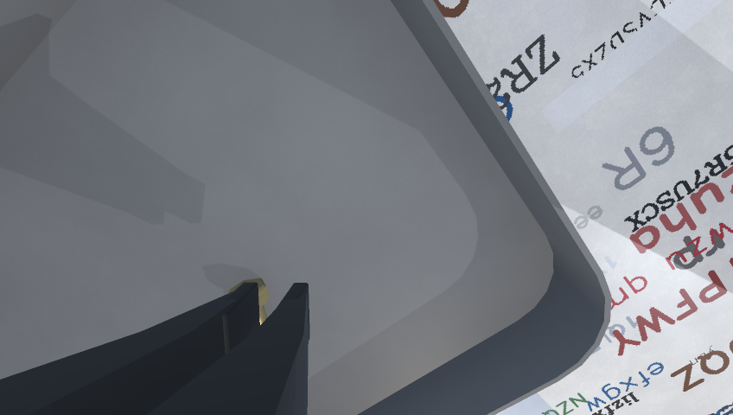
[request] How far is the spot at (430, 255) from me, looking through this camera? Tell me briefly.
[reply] I'd estimate 0.155 meters.
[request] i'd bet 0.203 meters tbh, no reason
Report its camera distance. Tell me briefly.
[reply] The depth is 0.155 meters.
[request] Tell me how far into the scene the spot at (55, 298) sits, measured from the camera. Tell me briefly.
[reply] Roughly 0.161 meters.
